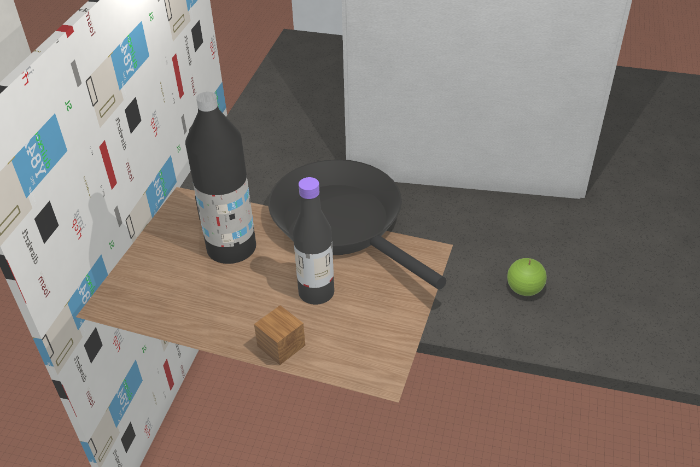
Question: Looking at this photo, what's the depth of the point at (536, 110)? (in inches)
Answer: The point at (536, 110) sits about 53.4 inches away.

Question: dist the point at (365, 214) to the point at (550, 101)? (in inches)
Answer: Estimated: 15 inches.

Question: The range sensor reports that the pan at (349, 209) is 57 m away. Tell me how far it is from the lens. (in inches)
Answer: Roughly 57.2 inches. The 57 m figure must have the wrong number or unit.

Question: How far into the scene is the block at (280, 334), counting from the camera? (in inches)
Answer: Roughly 46.1 inches from the viewpoint.

